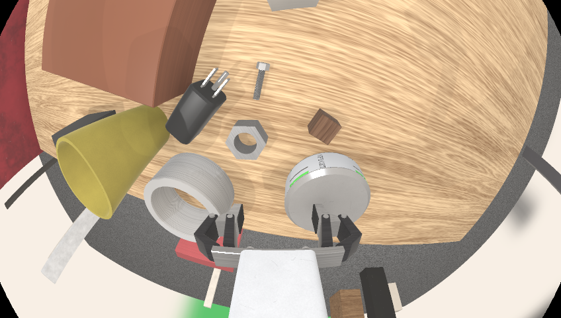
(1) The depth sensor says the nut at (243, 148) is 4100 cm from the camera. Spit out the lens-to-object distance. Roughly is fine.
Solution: About 18 cm, going by the photo. Is 4100 cm a typo?
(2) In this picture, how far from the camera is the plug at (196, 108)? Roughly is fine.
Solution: I'd say 13 cm.
